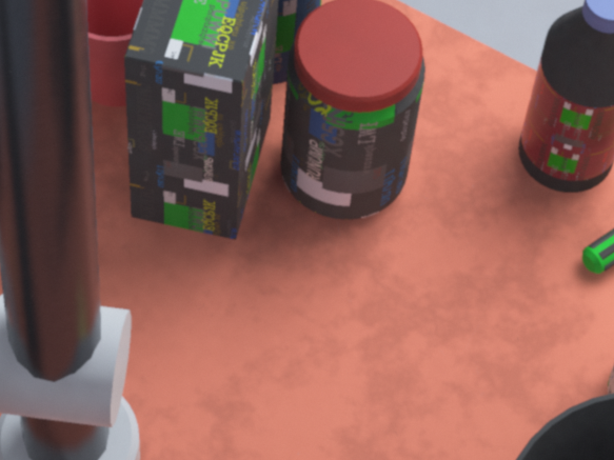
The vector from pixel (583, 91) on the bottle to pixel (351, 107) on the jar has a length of 14.3 centimetres.
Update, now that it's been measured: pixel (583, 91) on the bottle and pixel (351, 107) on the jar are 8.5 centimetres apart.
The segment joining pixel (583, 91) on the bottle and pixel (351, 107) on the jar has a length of 8.5 centimetres.
